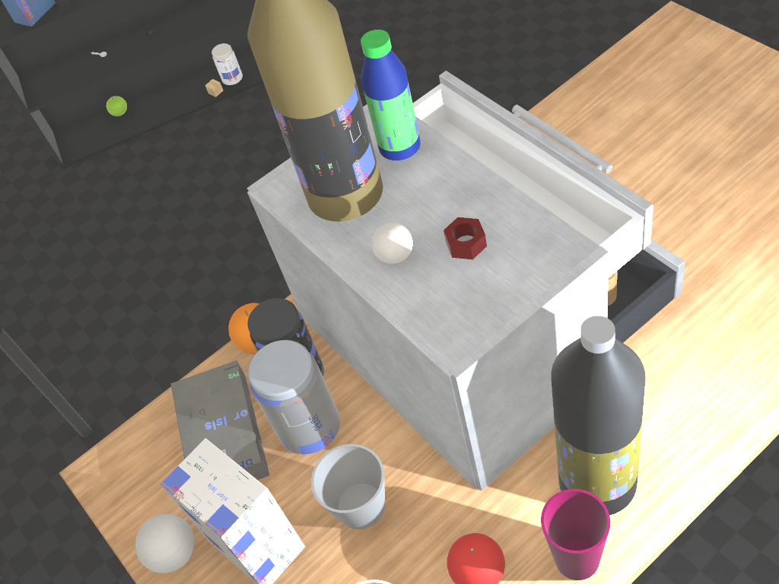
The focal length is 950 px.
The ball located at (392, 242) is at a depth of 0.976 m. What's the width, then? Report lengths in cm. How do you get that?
Distance = 97.6 cm (from the question)
Edges: (372, 243), (412, 243)
Size in pixels = 412 - 372 = 40 px
True size = distance · size in pixels / focal length = 97.6 · 40 / 950 = 4.1 cm
